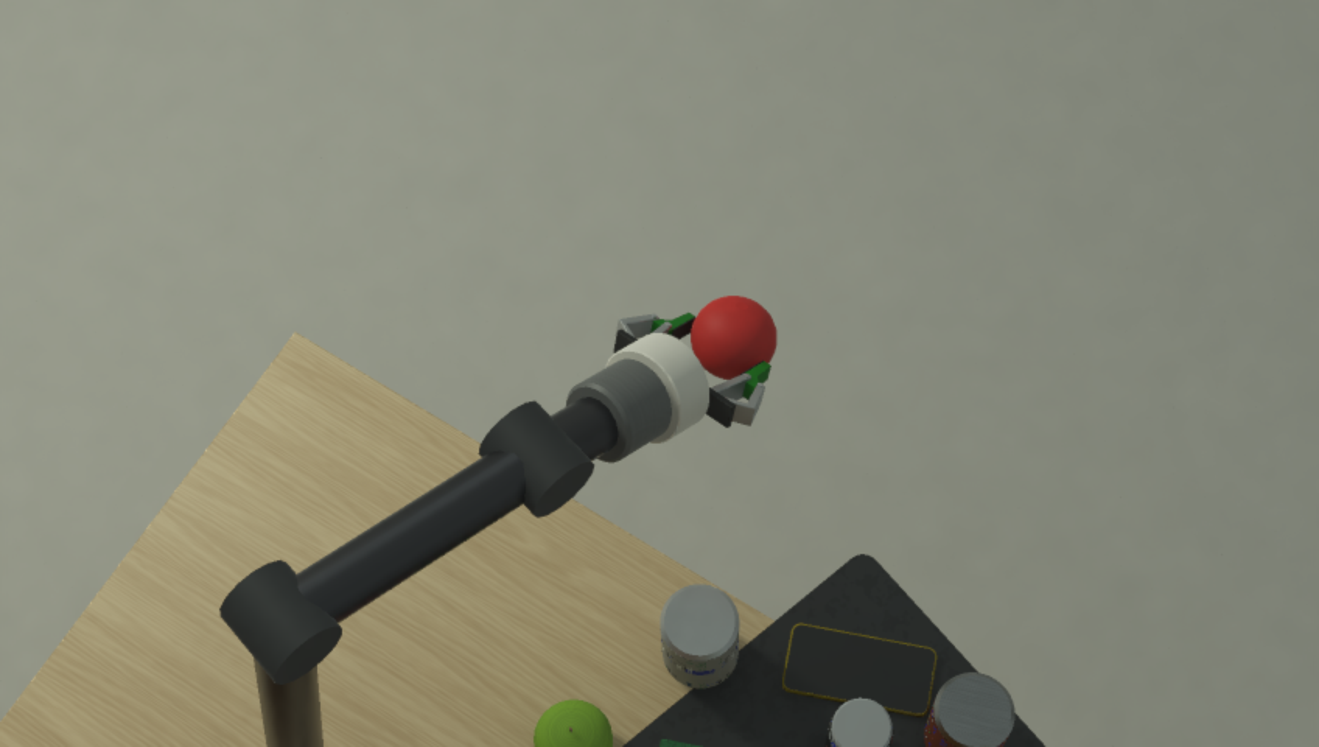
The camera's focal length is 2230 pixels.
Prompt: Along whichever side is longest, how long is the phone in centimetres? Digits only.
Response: 14

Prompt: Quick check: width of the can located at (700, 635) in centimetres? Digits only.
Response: 7

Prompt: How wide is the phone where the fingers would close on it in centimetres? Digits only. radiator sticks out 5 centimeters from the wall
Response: 6

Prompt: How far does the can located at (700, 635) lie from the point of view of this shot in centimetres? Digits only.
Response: 206

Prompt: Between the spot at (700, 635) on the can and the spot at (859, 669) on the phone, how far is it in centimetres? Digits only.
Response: 18

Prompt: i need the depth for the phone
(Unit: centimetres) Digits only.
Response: 215

